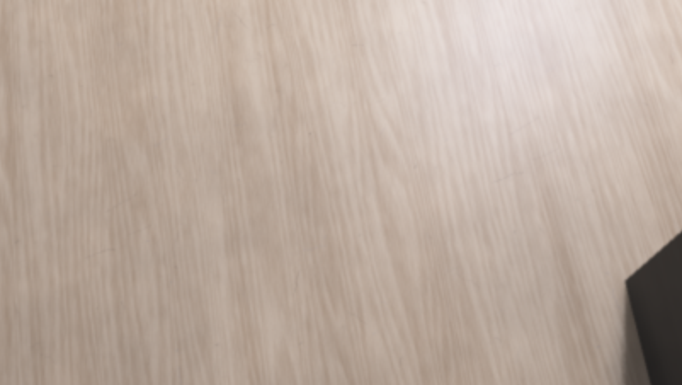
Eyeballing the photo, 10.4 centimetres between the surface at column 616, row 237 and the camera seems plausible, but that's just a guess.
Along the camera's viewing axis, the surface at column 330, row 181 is 38.9 centimetres out.
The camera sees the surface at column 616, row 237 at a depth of 37.1 centimetres.
